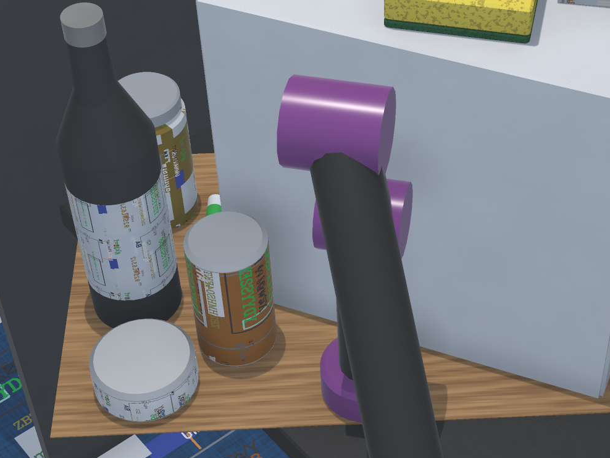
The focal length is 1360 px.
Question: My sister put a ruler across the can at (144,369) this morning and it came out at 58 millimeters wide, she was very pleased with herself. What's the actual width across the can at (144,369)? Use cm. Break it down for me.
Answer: True size ≈ 5.8 cm, as given
There's nothing to calculate: the width is 5.8 cm.
